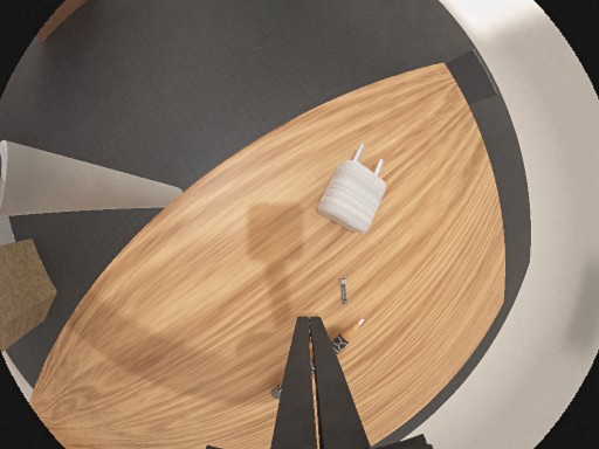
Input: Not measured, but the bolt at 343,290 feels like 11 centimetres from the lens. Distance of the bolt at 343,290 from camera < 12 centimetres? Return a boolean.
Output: false
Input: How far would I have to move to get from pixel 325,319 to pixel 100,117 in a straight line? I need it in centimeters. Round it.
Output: approx 136 centimetres
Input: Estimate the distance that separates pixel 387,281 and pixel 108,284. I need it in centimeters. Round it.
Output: That's roughly 23 centimetres.
